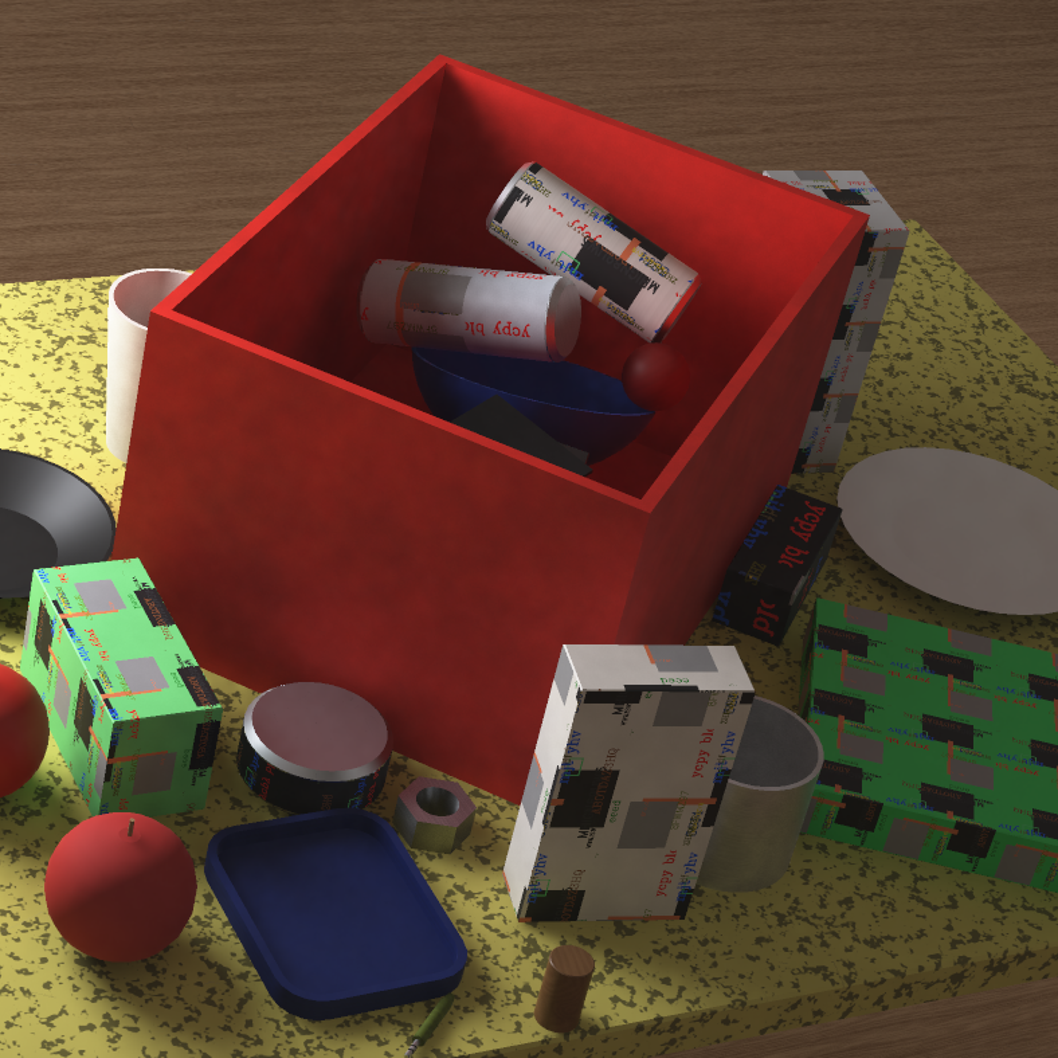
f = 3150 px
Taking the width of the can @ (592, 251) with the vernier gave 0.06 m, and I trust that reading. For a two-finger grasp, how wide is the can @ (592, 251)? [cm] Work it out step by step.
True size = 6.0 cm (given)
No estimate is needed, so the answer is 6.0 cm.
